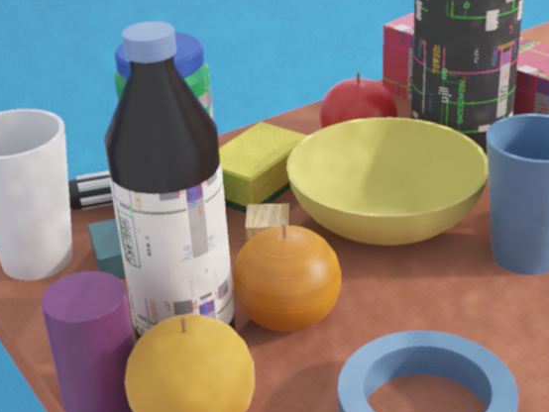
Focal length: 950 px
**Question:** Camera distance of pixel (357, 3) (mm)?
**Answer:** 3014

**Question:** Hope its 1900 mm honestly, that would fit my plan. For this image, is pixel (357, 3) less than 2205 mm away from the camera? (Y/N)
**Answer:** N

